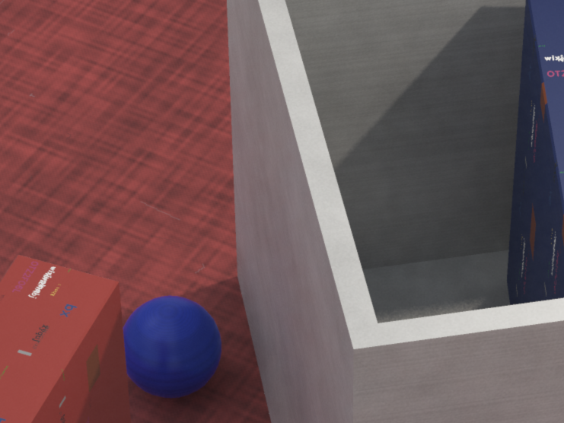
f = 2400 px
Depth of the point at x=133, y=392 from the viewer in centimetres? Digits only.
101.6
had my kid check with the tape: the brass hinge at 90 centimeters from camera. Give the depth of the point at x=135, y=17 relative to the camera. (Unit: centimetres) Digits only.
120.3
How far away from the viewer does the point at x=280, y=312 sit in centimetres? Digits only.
91.4
